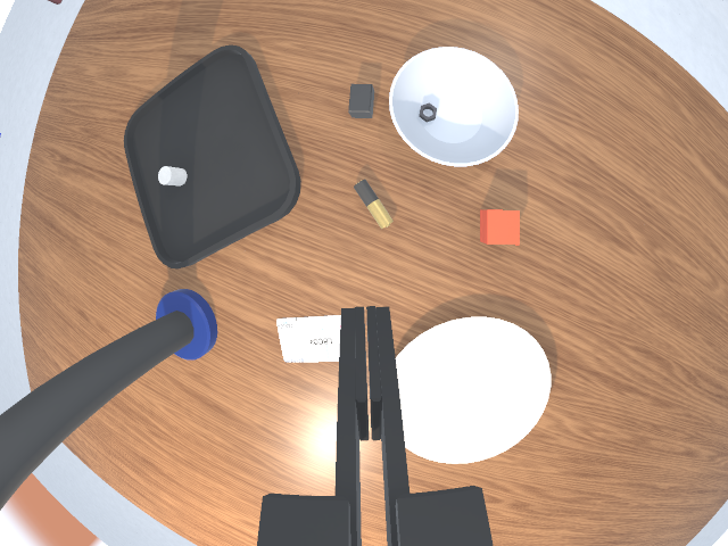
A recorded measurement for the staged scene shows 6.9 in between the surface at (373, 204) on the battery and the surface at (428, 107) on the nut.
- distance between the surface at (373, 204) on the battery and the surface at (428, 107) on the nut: 6.9 in.
